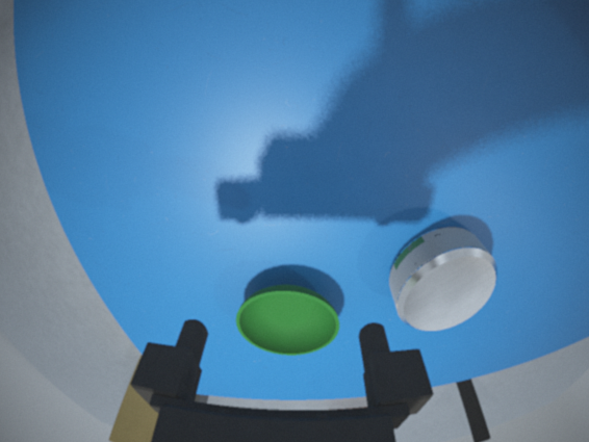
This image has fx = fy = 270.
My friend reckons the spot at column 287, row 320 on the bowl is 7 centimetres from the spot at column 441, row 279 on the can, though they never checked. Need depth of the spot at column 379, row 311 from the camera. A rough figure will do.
The camera is 23 centimetres from the spot at column 379, row 311.
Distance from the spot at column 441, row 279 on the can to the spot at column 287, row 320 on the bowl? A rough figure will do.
14 centimetres
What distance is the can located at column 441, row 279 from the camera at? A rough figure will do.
16 centimetres or so.
